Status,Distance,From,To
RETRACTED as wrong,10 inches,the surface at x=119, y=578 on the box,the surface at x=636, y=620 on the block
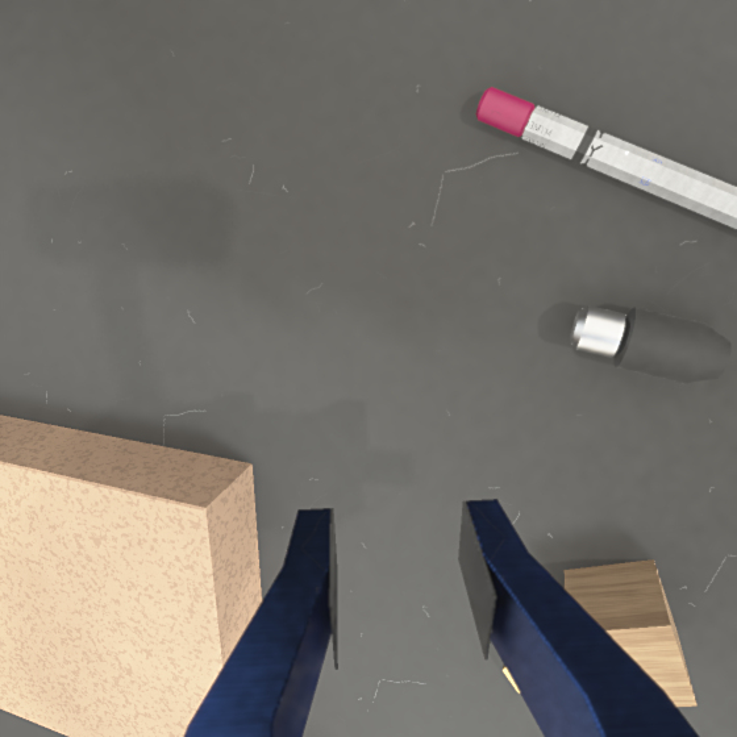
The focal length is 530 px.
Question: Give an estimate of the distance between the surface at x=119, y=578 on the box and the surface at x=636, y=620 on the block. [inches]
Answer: 7.6 inches.

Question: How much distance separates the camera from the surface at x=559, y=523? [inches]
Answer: 7.4 inches.

